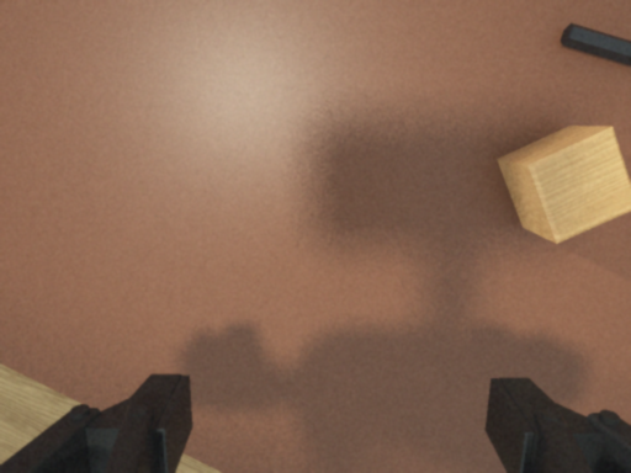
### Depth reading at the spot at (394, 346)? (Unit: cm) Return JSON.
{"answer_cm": 25.6}

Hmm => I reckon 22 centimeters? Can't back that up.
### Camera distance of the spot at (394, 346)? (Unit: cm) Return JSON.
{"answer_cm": 25.6}

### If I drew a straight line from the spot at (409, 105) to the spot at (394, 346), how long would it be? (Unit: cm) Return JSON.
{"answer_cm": 11.9}

